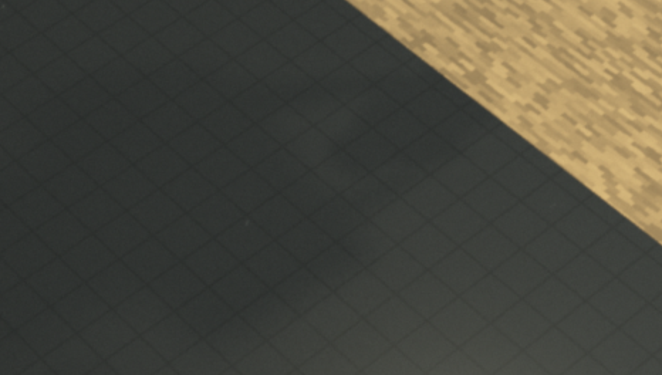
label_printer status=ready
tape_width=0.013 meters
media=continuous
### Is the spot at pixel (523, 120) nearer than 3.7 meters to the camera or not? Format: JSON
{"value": true}

